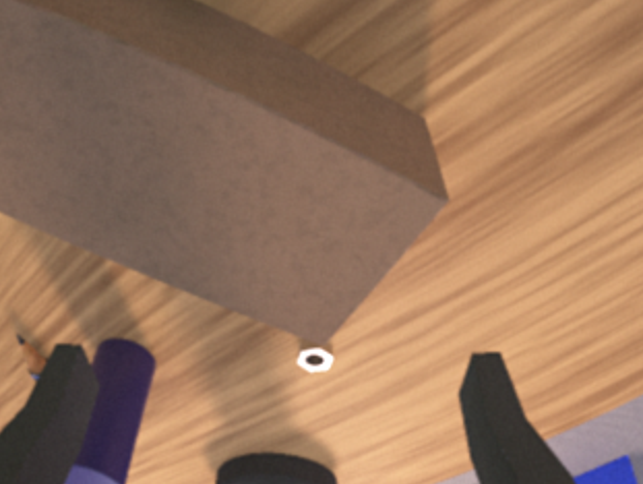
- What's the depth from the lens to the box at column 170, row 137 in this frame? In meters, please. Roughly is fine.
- 0.14 m
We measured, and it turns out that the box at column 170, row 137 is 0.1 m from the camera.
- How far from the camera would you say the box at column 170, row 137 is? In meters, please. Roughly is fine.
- 0.1 m
